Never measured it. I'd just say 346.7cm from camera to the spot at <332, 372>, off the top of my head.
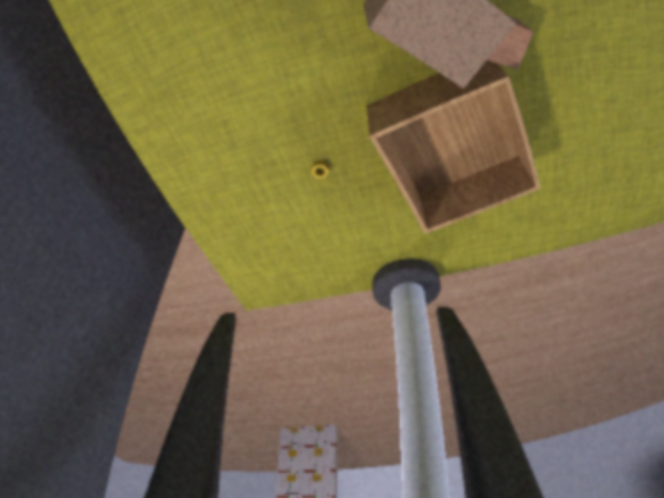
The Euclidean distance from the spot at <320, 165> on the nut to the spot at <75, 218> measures 37.9cm.
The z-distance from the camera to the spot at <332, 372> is 248.6cm.
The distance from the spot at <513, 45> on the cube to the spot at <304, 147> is 21.8cm.
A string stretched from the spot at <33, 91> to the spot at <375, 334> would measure 194.8cm.
